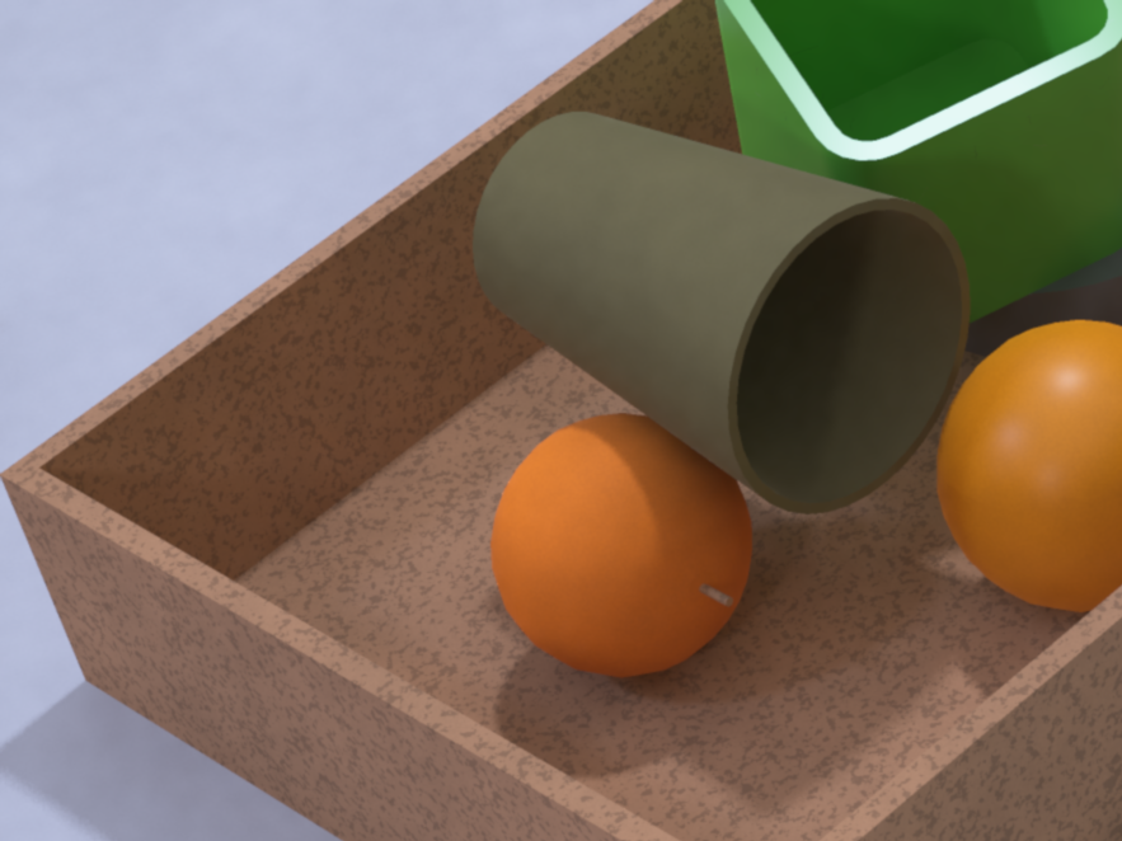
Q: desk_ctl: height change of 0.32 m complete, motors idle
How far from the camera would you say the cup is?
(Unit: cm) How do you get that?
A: Actual size ~ 13.2 cm
Edge pixels: (473, 252), (953, 385)
Size in pixels = sqrt((953 - 473)**2 + (385 - 252)**2) = 498 px
Focal length ~ 4880 px
Depth = focal length * actual size / size in pixels = 4880 * 13.2 / 498 = 129.3 cm
